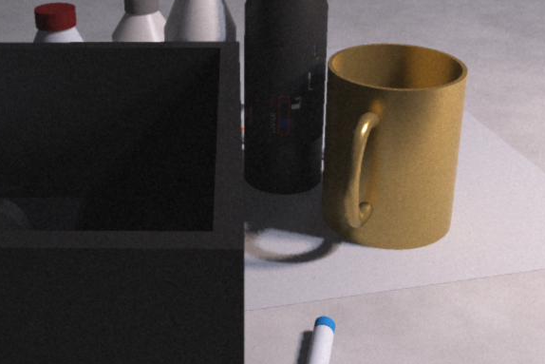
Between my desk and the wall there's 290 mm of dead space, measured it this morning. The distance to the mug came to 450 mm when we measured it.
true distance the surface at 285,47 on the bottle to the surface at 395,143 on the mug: 93 mm.
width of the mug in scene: 76 mm.
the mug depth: 450 mm.
